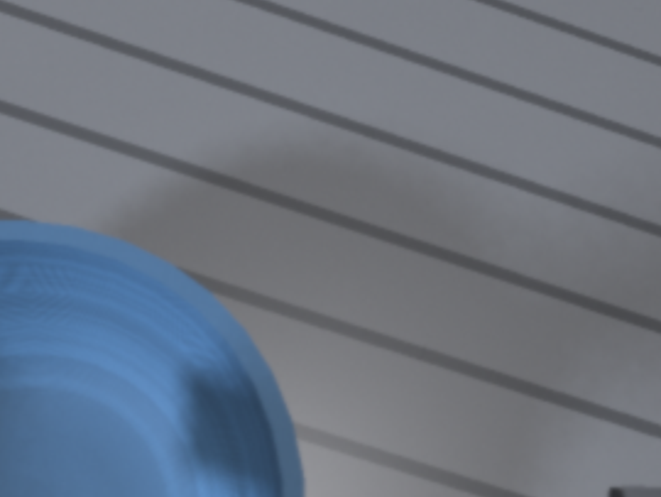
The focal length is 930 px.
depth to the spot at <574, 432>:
6.6 inches
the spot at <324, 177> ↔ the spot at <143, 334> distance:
1.8 inches
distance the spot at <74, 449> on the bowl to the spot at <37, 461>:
0.2 inches
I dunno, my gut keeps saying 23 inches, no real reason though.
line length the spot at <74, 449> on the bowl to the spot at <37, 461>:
0.2 inches
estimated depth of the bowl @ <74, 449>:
6.3 inches
